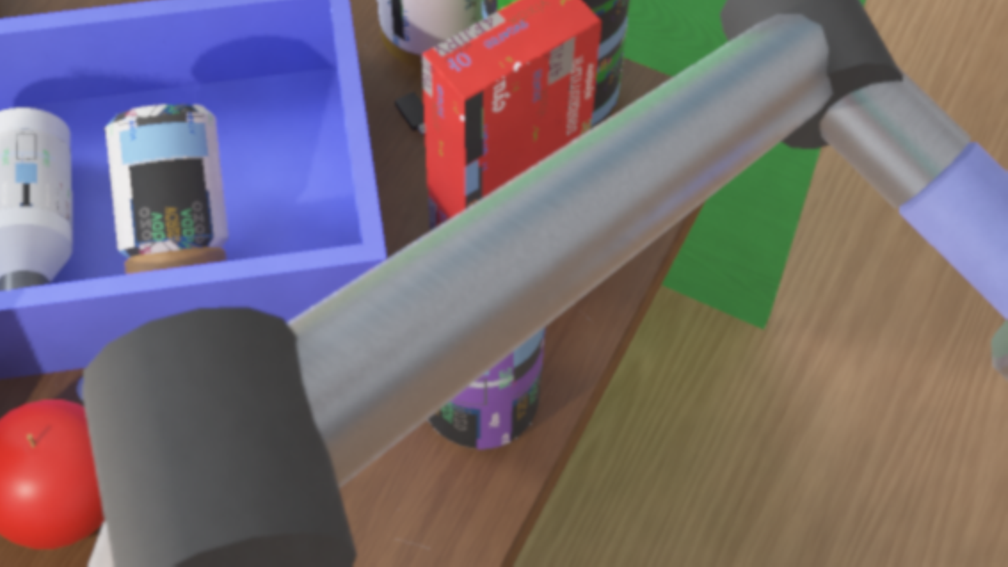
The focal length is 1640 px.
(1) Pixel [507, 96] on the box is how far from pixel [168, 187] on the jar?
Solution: 7.7 inches
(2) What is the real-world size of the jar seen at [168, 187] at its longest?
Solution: 3.5 inches
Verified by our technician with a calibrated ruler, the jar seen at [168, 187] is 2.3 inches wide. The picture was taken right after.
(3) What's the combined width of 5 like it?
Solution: 11.5 inches
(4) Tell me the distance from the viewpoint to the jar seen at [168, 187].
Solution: 34.7 inches
